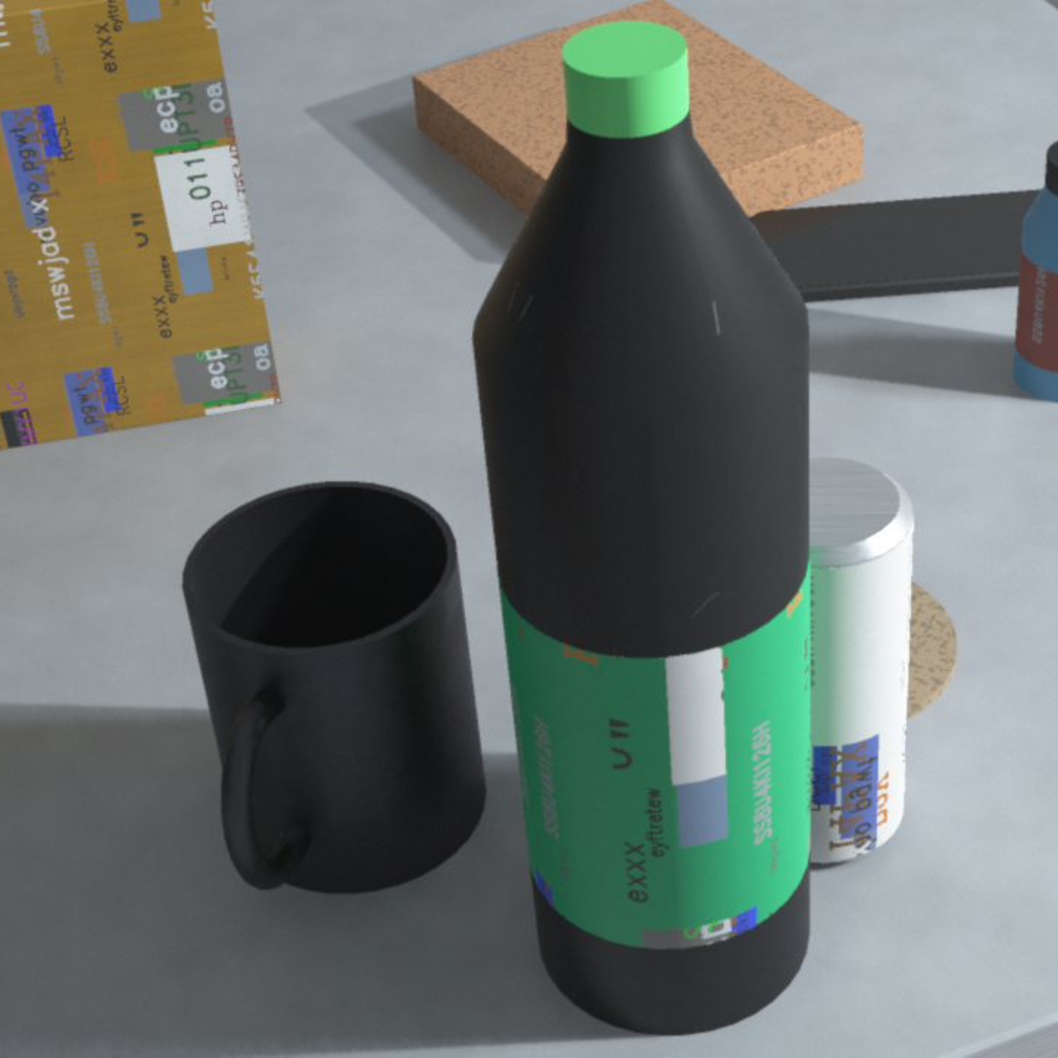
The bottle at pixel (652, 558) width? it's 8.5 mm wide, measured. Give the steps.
8.5 mm can't be right, so I'll go by the picture.
Distance from the camera ~ 61.1 cm
Edge pixels: (494, 528), (809, 527)
Size in the image = sqrt((809 - 494)**2 + (528 - 527)**2) = 315 px
Focal length ~ 2270 px
True size = distance from the camera * size in the image / focal length = 61.1 * 315 / 2270 = 8.5 cm
